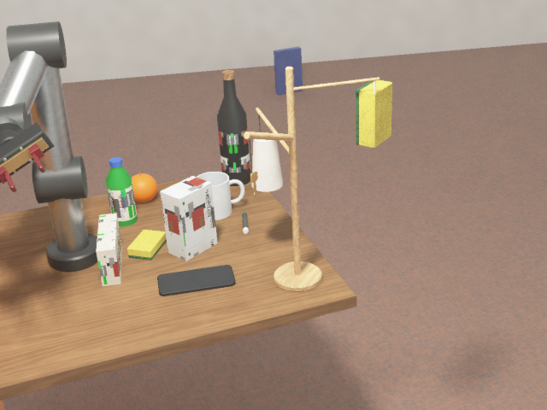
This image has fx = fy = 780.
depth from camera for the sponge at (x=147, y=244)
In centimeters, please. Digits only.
175
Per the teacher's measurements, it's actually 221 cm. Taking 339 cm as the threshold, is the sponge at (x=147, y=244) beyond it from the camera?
no
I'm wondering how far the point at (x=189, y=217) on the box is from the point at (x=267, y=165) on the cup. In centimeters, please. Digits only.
27
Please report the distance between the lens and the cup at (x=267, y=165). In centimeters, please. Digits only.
204
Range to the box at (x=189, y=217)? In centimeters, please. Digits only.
214
